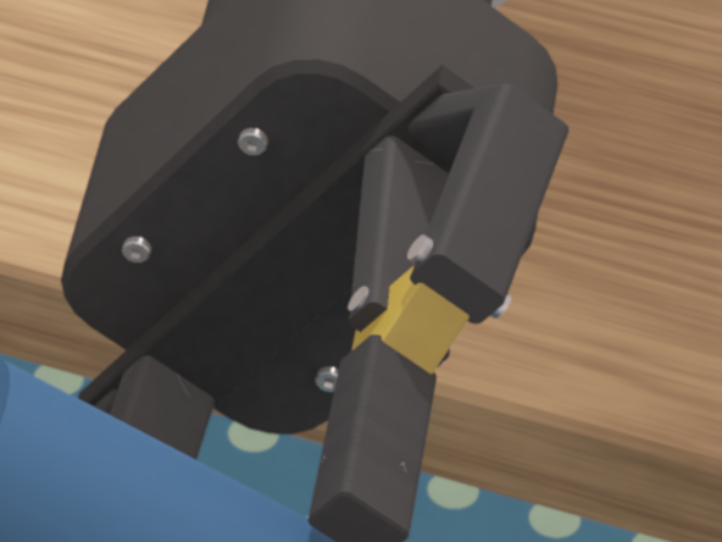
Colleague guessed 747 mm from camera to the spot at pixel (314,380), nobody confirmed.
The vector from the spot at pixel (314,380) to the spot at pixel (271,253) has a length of 36 mm.
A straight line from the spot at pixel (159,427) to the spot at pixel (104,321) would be 24 mm long.
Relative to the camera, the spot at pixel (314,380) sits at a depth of 681 mm.
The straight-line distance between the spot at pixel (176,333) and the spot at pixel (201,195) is 28 mm.
